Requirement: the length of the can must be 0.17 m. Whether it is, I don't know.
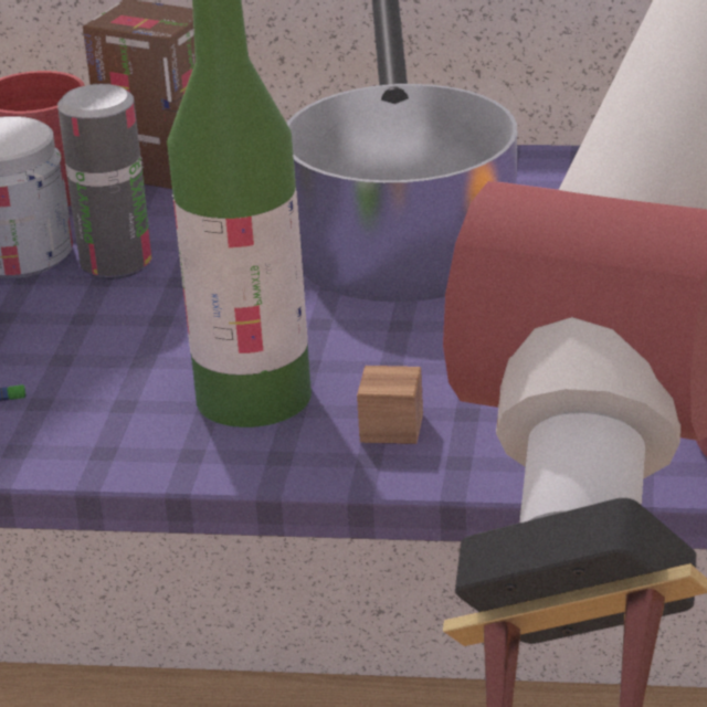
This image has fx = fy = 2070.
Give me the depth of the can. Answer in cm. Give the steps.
Physical size ≈ 13.9 cm
Edges: (93, 85), (119, 277)
Size in pixels = √((119 − 93)² + (277 − 85)²) = 194 px
Distance from the camera = focal length × physical size ÷ size in pixels = 2070 × 13.9 ÷ 194 = 148.3 cm
